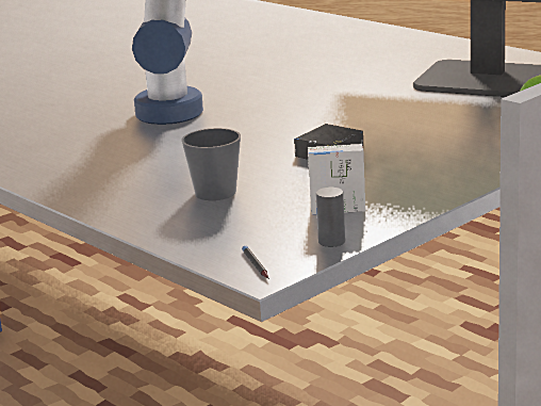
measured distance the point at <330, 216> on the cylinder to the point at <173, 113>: 1.9 feet
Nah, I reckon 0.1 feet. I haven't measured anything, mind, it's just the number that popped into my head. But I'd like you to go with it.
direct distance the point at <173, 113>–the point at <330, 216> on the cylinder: 1.9 feet
